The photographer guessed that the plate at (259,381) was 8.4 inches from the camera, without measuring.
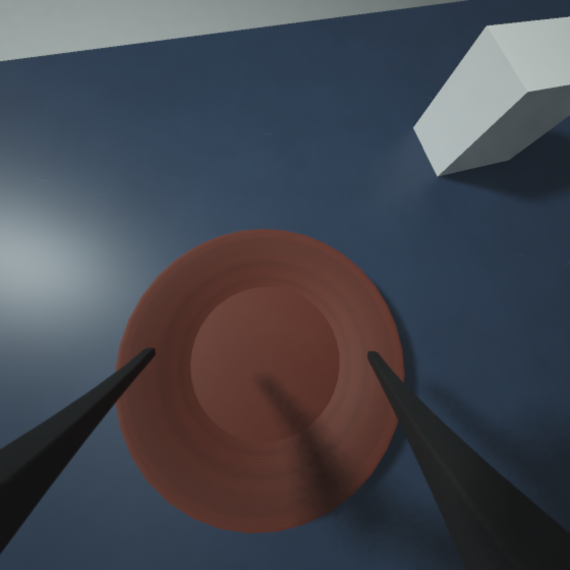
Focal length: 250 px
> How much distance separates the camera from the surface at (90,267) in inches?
Close to 7.7 inches.
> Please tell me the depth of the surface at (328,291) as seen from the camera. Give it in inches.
Approximately 7.9 inches.
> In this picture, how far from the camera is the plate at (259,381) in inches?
7.3 inches, roughly.
